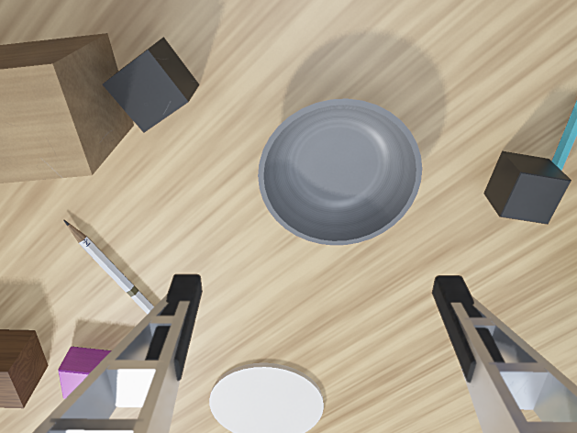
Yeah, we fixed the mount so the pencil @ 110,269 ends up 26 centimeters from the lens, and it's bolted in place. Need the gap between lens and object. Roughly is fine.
The answer is 26 centimeters.
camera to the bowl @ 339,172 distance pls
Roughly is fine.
23 centimeters from the camera.
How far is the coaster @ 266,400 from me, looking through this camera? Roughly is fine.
It's 32 centimeters away.
